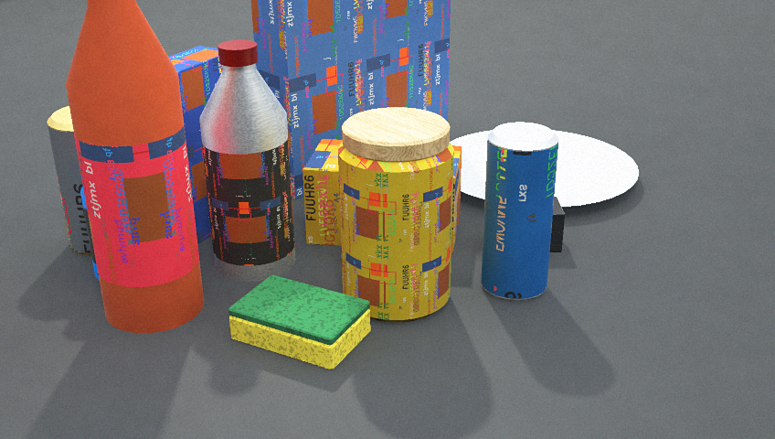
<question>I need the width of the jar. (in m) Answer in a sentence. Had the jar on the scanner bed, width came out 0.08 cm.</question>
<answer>About 0.08 m, going by the photo. Is 0.08 cm a typo?</answer>
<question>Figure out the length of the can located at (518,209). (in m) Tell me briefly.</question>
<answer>Roughly 0.14 m at its longest.</answer>
